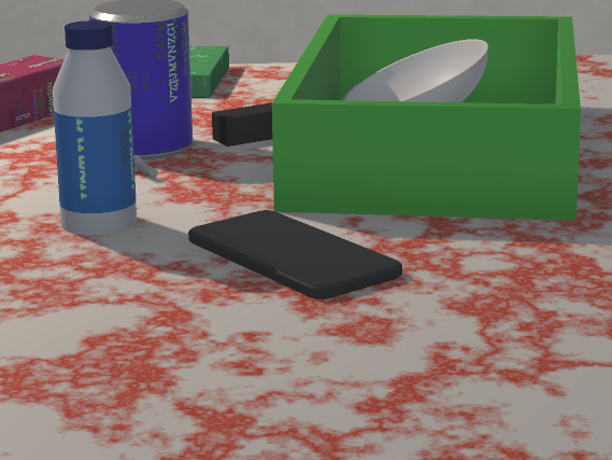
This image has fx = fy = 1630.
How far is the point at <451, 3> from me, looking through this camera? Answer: About 4360mm from the camera.
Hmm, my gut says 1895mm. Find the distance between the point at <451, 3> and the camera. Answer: 4360mm, roughly.
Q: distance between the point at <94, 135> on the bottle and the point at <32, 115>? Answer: roughly 311mm
